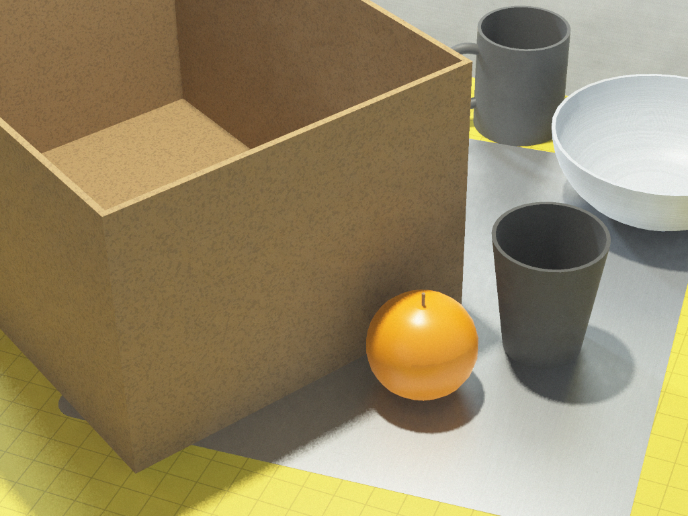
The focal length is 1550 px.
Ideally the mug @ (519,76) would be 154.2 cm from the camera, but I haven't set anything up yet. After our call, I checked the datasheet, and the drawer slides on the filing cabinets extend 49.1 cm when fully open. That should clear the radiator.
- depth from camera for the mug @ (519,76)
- 136 cm
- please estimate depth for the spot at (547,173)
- 136.8 cm
